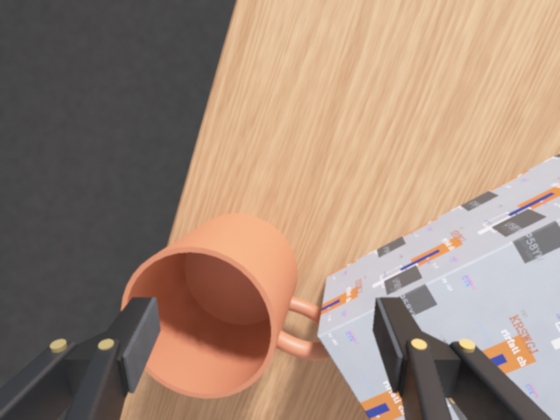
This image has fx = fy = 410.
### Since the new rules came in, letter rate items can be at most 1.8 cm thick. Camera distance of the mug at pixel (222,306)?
31.3 cm

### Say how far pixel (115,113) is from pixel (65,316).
34.7 cm

